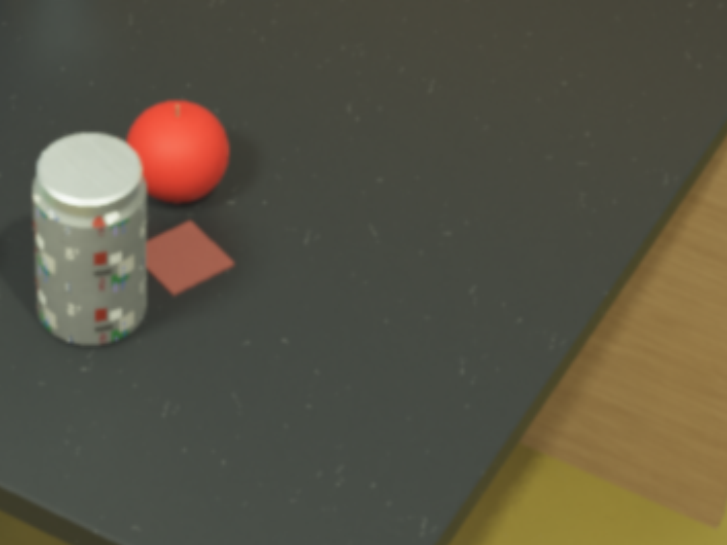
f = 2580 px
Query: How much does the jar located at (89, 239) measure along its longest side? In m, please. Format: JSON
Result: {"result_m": 0.15}
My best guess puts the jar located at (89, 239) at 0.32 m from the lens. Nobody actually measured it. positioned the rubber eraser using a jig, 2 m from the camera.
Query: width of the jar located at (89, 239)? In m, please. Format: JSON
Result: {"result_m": 0.07}
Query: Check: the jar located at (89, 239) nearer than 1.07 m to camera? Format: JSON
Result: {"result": false}
